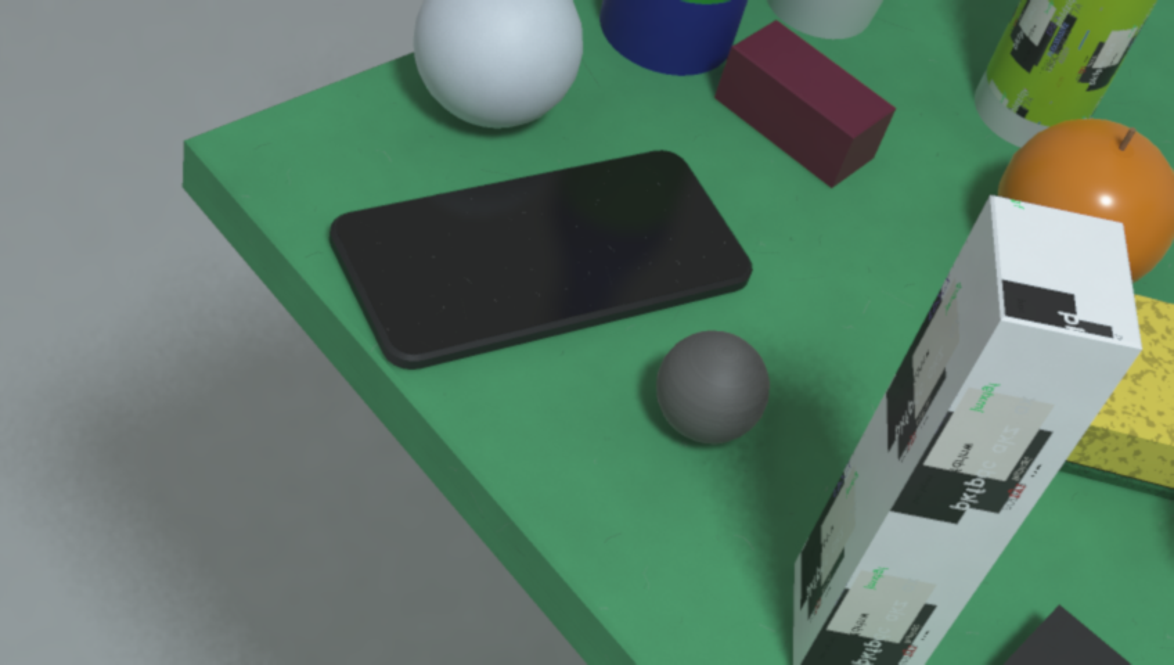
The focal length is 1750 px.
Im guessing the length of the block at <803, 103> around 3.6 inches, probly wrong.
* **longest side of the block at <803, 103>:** 2.9 inches
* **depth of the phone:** 25.8 inches
